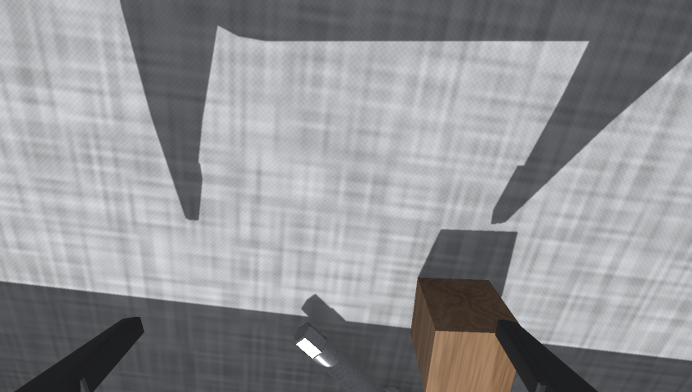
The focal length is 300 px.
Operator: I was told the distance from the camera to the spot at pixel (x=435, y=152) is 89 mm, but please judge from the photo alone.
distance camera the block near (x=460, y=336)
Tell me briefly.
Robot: The distance from the camera to the block near (x=460, y=336) is 98 mm.
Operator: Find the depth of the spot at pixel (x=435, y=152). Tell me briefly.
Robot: The spot at pixel (x=435, y=152) has a depth from the camera of 107 mm.
